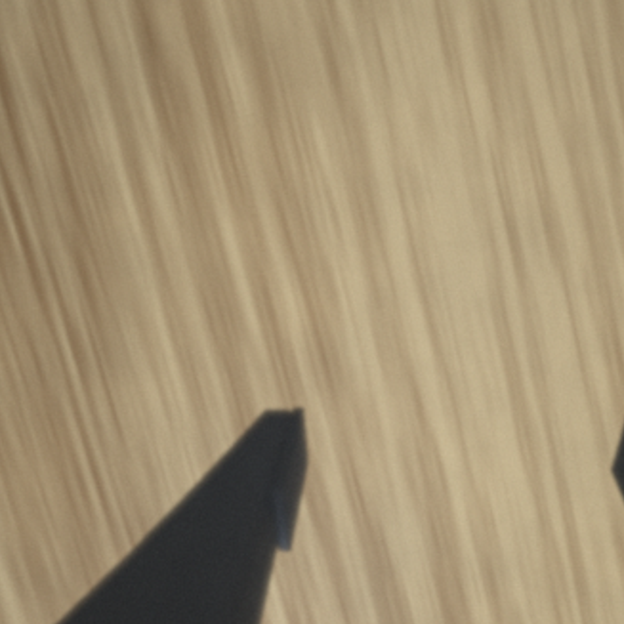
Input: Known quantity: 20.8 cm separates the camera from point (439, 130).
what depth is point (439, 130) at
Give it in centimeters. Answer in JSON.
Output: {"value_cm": 20.8}
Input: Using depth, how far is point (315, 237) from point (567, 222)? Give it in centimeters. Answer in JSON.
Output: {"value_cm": 10.7}
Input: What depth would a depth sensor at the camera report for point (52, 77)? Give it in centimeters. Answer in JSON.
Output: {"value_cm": 22.1}
